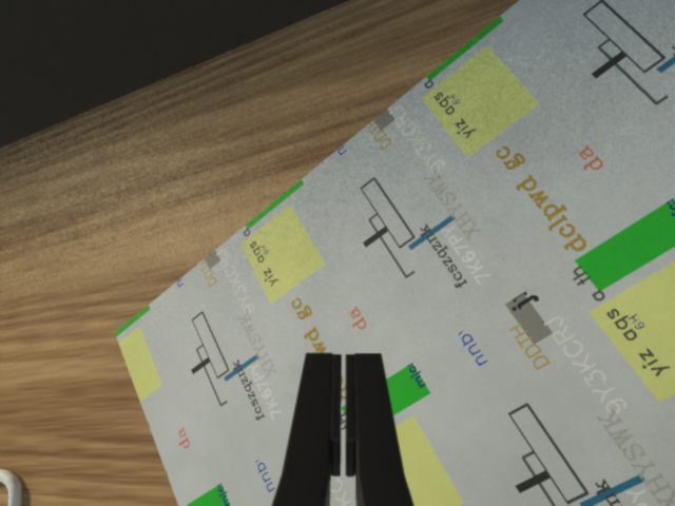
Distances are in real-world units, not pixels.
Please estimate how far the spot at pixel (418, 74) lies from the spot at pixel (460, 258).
3.4 inches
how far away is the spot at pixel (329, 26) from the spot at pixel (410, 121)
2.8 inches
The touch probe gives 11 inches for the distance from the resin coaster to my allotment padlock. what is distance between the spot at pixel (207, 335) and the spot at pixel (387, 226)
4.3 inches
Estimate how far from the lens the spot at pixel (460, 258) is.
7.6 inches
